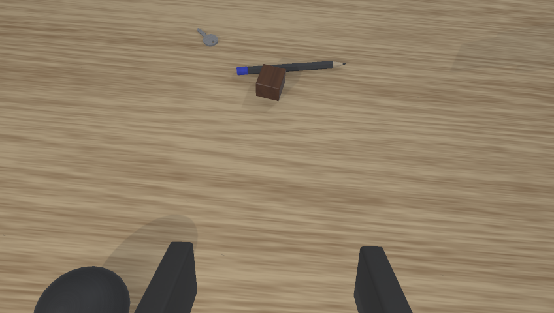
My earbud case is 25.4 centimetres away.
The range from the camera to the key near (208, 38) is 43.6 centimetres.
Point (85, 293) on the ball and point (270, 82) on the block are 27.1 centimetres apart.
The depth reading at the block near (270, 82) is 38 centimetres.
